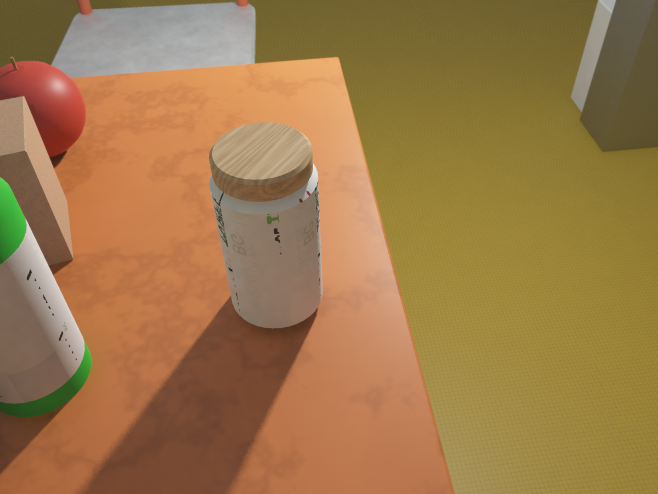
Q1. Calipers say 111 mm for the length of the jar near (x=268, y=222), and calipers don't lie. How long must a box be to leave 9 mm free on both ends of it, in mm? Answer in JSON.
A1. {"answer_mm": 129}

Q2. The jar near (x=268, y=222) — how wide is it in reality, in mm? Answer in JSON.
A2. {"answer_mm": 50}

